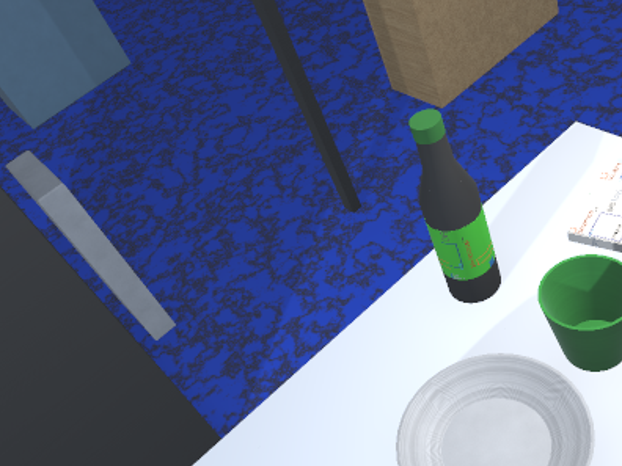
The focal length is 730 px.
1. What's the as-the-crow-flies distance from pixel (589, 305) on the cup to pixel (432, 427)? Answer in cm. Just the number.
19.8
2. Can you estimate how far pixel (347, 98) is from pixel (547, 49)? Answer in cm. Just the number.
70
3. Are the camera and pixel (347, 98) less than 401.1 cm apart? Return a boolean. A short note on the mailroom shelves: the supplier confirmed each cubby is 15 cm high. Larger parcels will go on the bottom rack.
True
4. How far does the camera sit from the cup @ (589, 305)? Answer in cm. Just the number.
70.5
